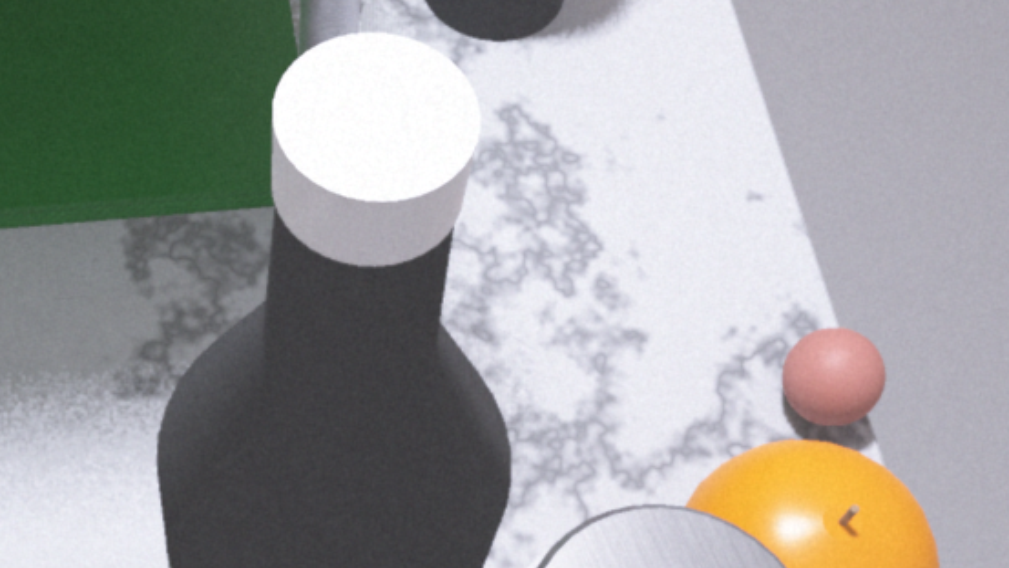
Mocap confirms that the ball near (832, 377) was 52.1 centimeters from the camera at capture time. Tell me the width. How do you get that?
Depth = 52.1 cm (given)
Edge pixels: (798, 412), (869, 341)
Span in the image = √((869 - 798)² + (412 - 341)²) = 100 px
Focal length ≈ 1520 px
Physical span = depth × span in the image / focal length = 52.1 × 100 / 1520 = 3.4 cm
